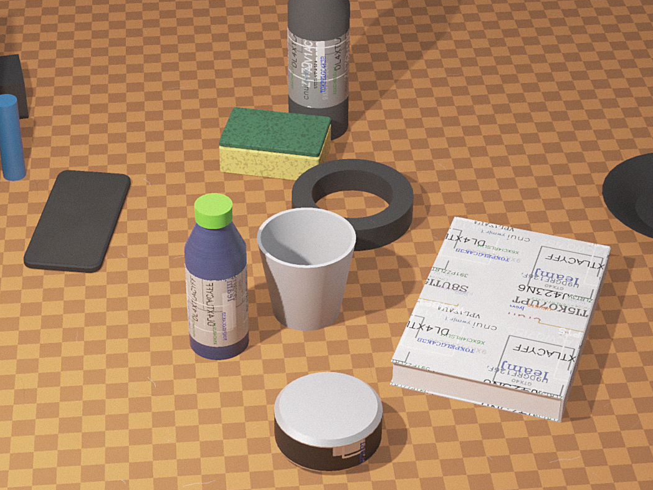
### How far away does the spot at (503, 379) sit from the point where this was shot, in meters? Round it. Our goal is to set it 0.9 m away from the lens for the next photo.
1.3

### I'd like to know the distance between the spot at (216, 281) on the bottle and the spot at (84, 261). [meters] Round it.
0.2

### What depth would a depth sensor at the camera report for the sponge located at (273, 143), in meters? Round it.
1.6

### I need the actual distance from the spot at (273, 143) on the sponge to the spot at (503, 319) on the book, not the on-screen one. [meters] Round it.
0.3

